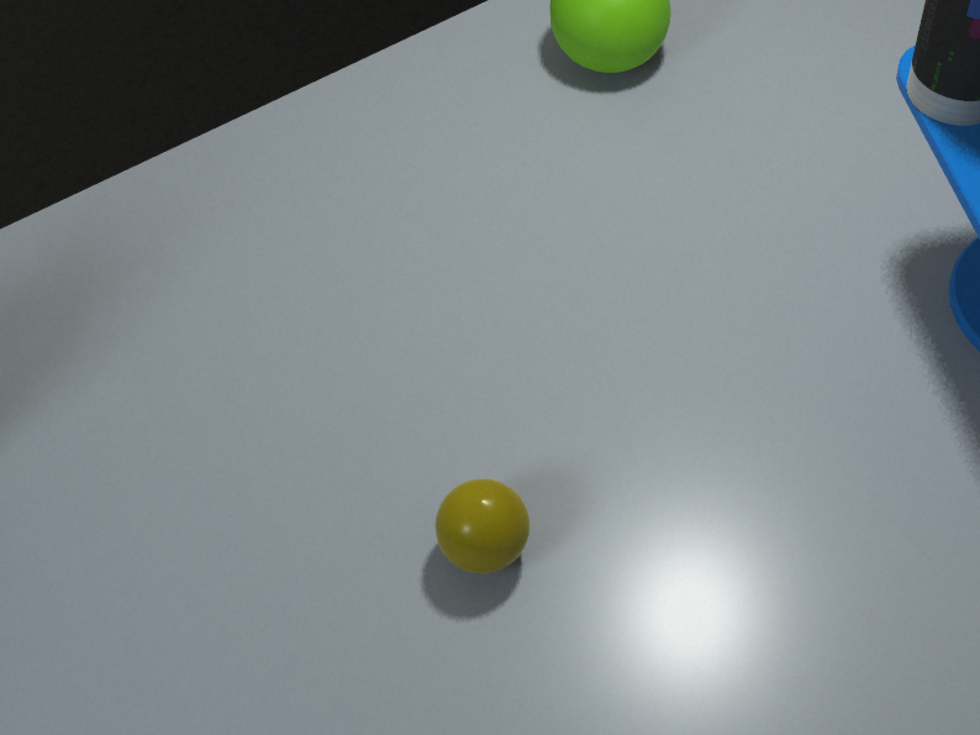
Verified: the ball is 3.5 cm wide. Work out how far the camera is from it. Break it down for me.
True size ~ 3.5 cm (from the question)
Opposite edges: (435, 525), (528, 525)
Size in pixels = 528 - 435 = 93 px
Focal length ~ 1440 px
Distance from the camera = focal length * true size / size in pixels = 1440 * 3.5 / 93 = 54.2 cm
